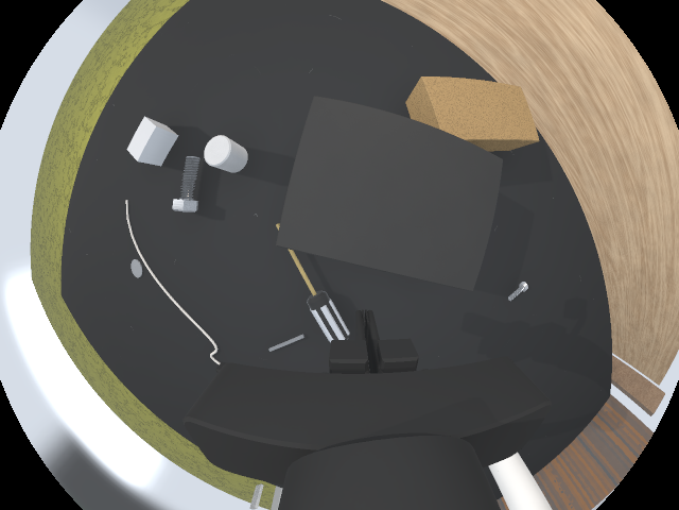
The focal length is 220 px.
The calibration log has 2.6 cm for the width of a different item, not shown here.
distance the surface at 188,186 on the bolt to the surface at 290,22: 21.8 cm.
